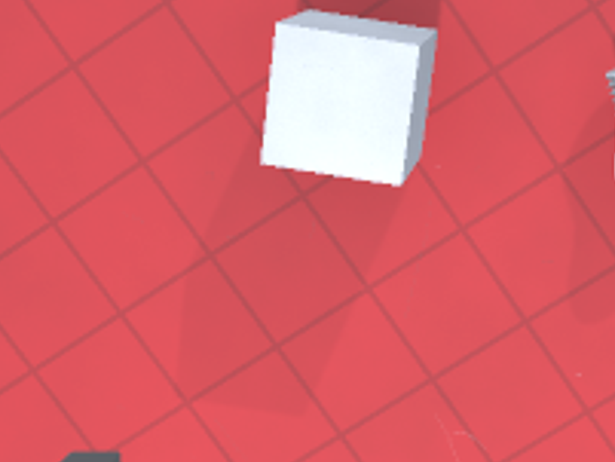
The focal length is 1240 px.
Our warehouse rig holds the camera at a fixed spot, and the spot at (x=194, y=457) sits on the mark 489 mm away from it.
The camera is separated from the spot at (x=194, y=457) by 489 mm.
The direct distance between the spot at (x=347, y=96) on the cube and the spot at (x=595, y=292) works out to 120 mm.
